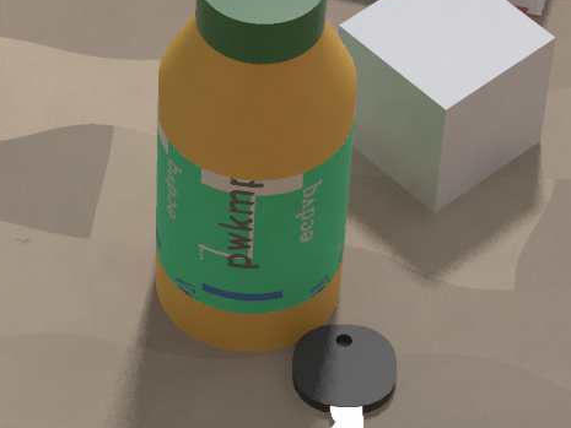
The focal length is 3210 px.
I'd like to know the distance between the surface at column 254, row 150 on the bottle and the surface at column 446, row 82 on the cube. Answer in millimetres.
Approx. 83mm
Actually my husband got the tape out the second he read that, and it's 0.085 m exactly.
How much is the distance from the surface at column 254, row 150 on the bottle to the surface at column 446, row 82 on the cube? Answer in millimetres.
85mm
